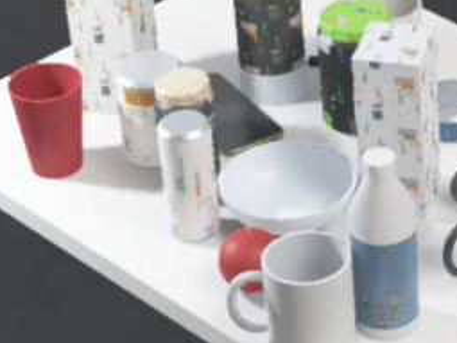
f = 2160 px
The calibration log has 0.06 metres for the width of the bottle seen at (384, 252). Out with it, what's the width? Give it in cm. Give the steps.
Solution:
Real size = 6.0 cm, as given
There's nothing to calculate: the width is 6.0 cm.
